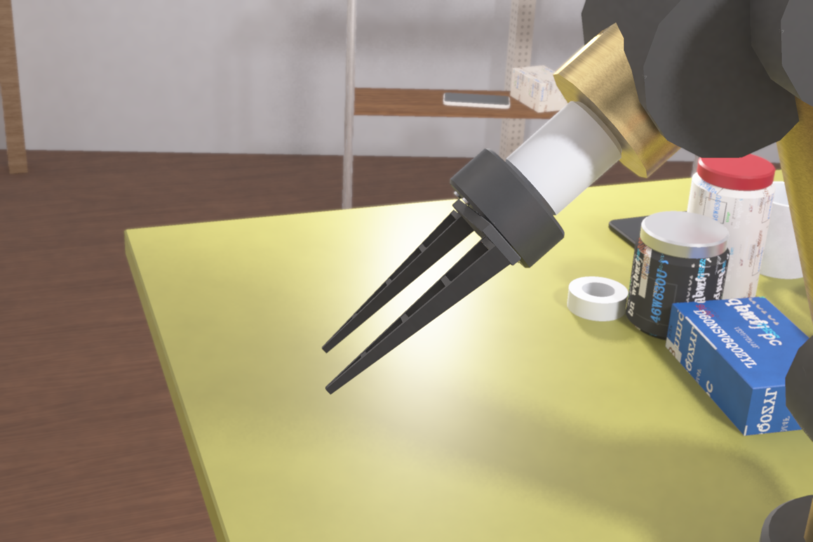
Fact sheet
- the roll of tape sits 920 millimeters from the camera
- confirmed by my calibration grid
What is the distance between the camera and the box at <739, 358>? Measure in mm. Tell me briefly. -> Depth: 804 millimeters.
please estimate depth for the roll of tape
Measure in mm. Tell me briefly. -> 920 millimeters.
